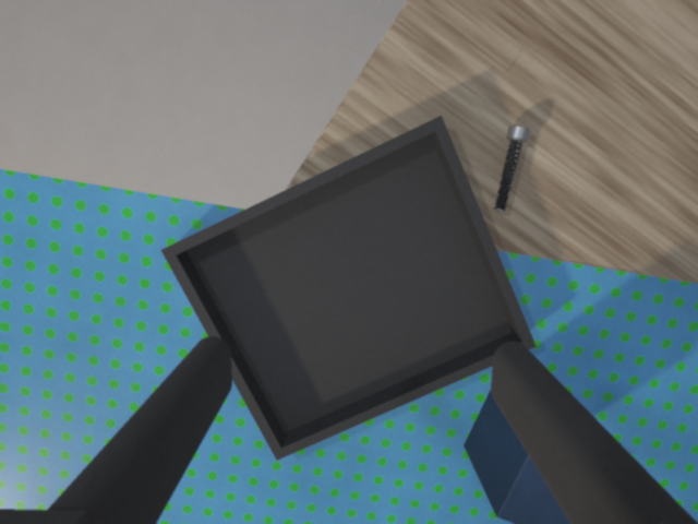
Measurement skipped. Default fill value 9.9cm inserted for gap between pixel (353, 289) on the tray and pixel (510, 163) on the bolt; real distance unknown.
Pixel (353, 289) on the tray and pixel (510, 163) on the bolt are 11.8cm apart.
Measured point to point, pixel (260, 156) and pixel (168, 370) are 66.4cm apart.
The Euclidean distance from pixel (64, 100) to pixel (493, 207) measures 91.6cm.
